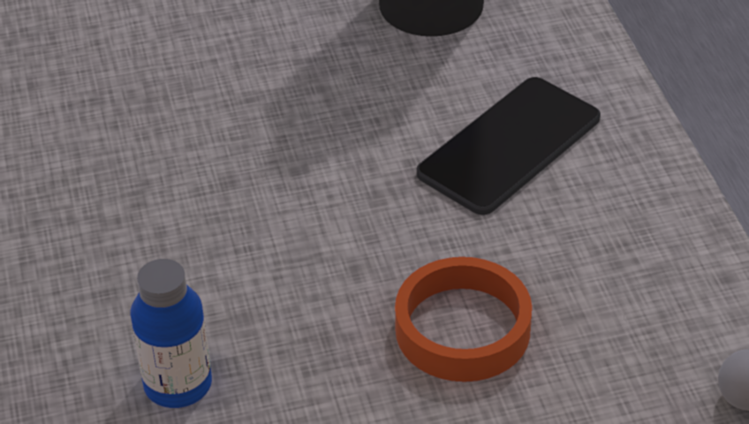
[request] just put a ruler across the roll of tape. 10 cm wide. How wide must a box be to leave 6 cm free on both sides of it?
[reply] 22 cm
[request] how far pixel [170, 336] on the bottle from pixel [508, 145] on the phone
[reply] 37.2 cm
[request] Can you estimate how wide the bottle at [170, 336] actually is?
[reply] 5 cm
